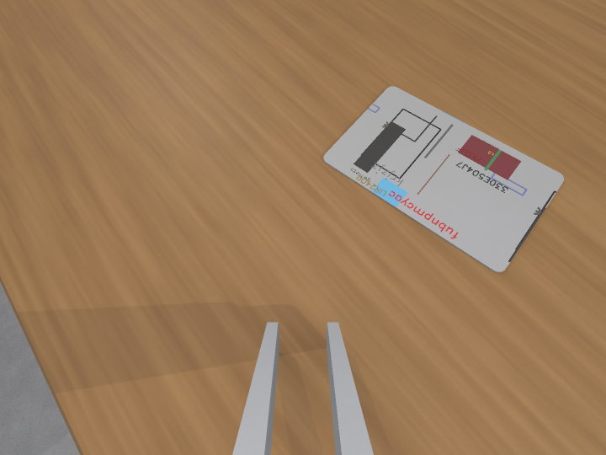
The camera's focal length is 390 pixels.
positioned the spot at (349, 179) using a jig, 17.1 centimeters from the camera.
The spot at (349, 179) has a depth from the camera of 17.1 centimeters.
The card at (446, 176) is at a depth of 16.7 centimeters.
